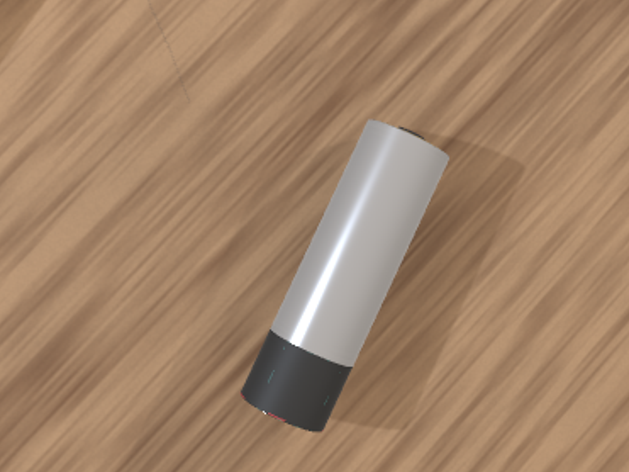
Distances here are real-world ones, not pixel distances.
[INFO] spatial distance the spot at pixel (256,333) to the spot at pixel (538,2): 4.2 inches
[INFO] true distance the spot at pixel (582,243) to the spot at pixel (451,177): 1.5 inches
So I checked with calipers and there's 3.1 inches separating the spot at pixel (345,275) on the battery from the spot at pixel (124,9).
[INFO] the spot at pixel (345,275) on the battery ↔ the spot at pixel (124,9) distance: 3.1 inches
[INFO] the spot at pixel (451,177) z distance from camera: 9.8 inches
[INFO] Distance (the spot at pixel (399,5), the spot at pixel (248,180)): 2.2 inches
